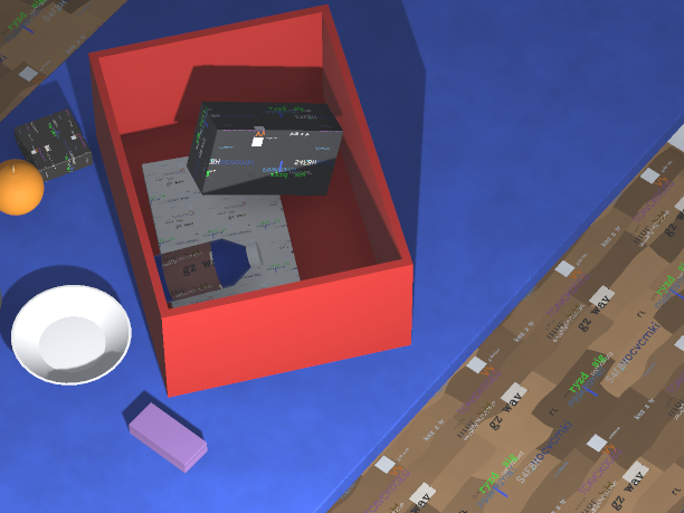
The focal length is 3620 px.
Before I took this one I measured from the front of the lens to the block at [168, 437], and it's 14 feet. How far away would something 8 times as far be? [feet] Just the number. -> 112
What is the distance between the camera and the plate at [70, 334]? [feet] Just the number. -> 14.3
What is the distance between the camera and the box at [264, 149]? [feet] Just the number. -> 14.4
